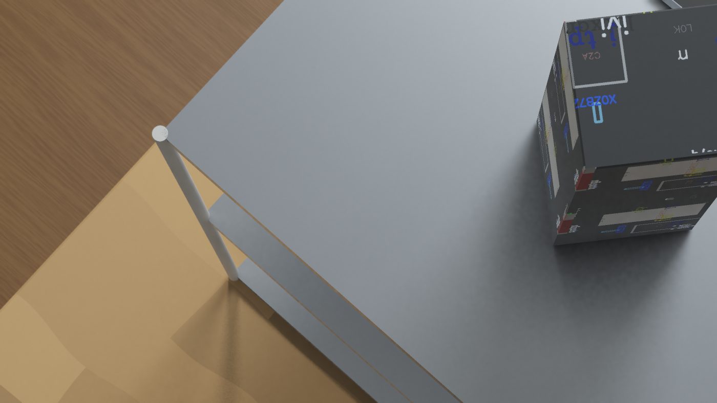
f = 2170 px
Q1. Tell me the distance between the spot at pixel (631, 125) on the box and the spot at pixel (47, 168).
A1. 1623 mm.

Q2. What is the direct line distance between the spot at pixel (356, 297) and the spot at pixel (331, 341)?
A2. 485 mm.

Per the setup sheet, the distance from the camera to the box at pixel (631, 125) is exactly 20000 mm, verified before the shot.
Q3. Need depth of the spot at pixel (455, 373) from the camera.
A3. 1092 mm.

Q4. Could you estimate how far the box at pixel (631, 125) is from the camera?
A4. That 20000 mm doesn't fit this picture. I'd estimate 912 mm.

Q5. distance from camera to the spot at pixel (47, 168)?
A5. 2467 mm.

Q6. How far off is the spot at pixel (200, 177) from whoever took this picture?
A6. 1619 mm.

